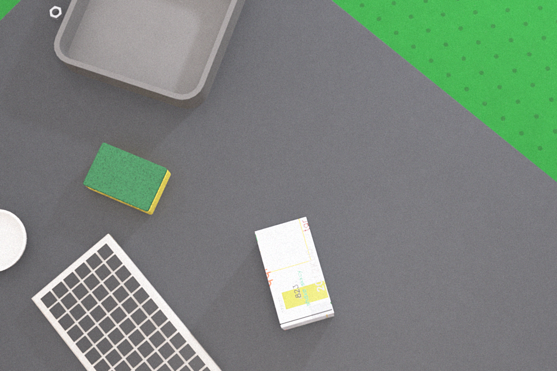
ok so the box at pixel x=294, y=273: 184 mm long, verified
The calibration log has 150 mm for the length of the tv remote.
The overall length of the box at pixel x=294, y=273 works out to 184 mm.
